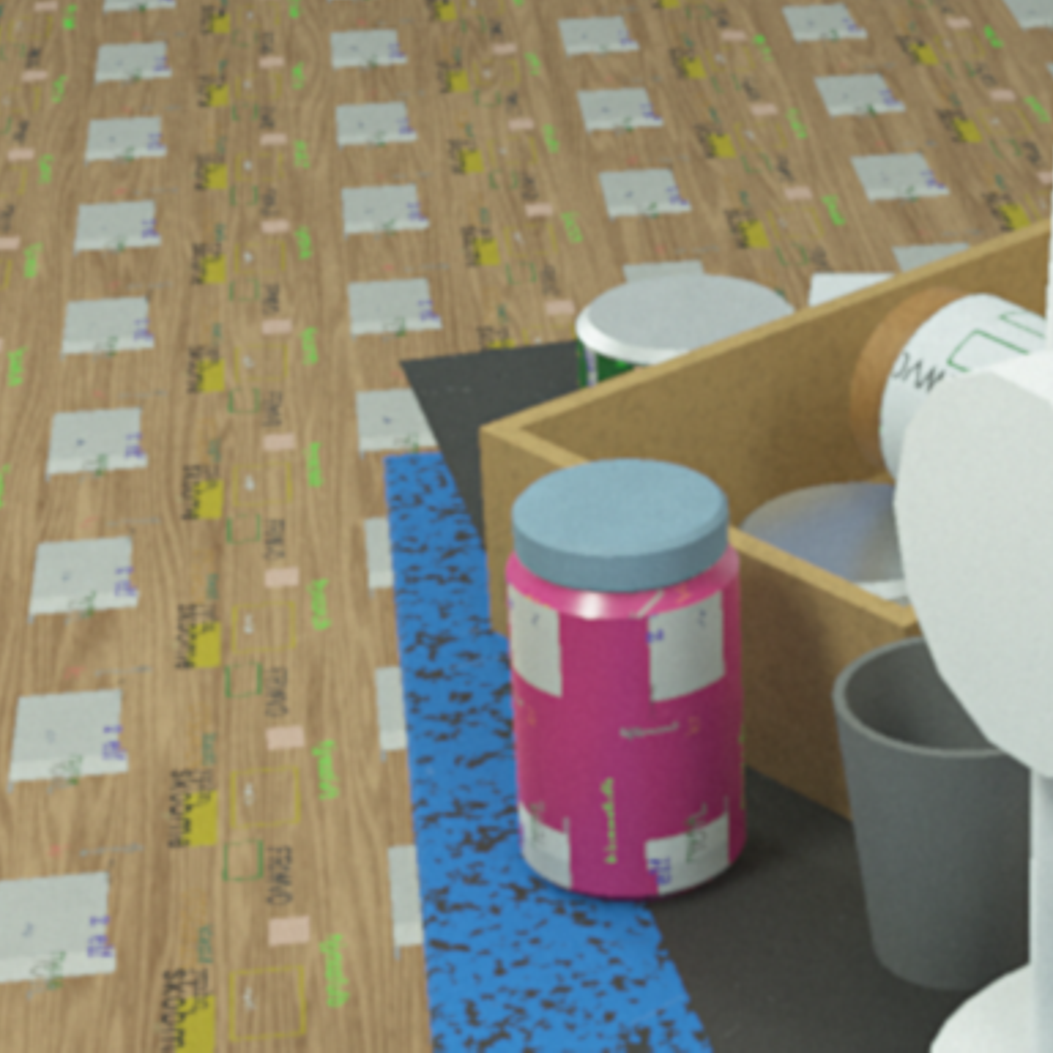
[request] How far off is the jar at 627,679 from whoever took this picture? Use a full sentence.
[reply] The camera sees the jar at 627,679 at a depth of 1.004m.
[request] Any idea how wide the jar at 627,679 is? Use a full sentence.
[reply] The width across the jar at 627,679 works out to 0.065m.
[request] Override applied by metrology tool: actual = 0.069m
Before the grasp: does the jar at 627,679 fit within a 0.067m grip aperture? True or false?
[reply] false
